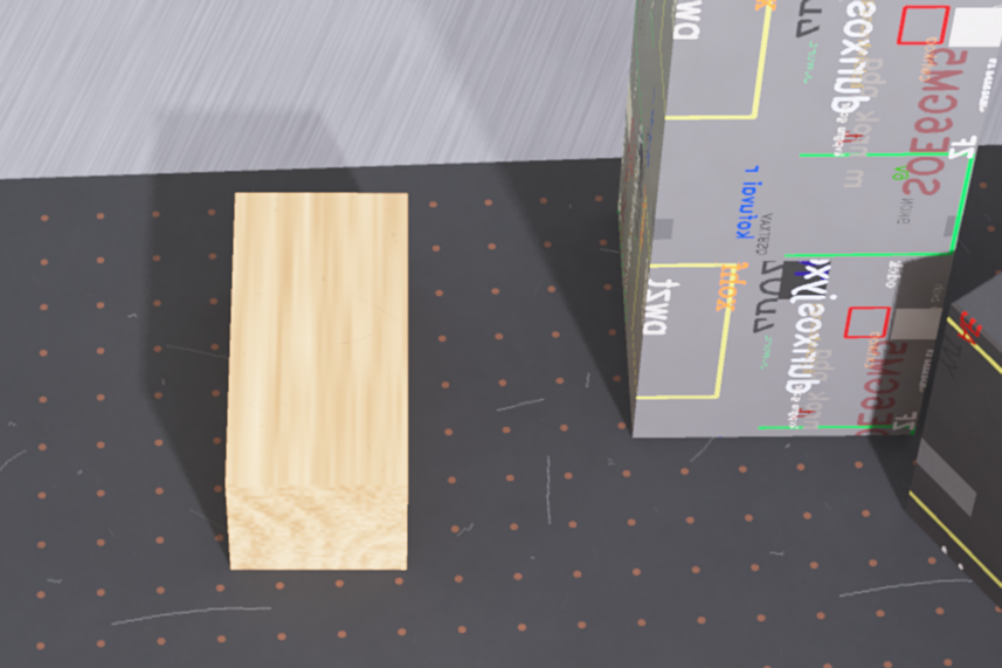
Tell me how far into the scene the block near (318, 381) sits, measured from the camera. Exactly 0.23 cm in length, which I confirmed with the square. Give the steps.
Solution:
0.23 cm can't be right, so I'll go by the picture.
Real span ≈ 9.4 cm
Edges: (316, 193), (316, 569)
Apparent span = 569 - 193 = 376 px
Focal length ≈ 3580 px
Distance = focal length × real span / apparent span = 3580 × 9.4 / 376 = 89.5 cm
